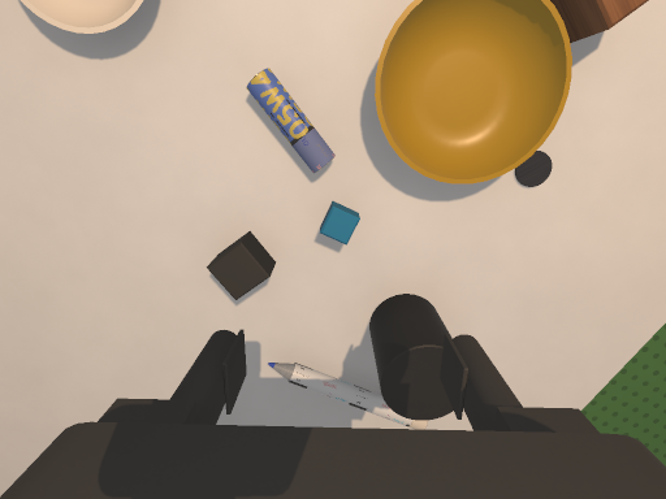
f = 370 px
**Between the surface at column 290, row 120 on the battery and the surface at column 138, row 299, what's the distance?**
approximately 17.7 centimetres

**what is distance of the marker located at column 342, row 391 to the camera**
approximately 28.6 centimetres

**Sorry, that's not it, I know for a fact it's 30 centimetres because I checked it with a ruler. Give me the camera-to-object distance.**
30 centimetres

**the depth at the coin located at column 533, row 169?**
approximately 25.7 centimetres

